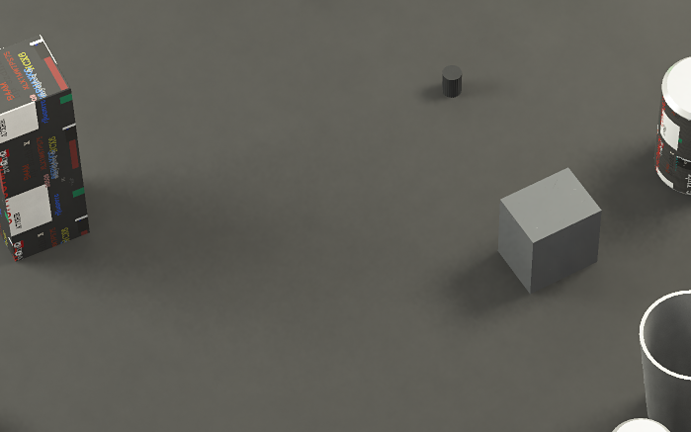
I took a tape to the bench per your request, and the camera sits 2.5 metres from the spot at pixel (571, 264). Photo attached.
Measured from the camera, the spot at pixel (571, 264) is 2.5 metres away.
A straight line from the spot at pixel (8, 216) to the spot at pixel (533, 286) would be 0.4 metres long.
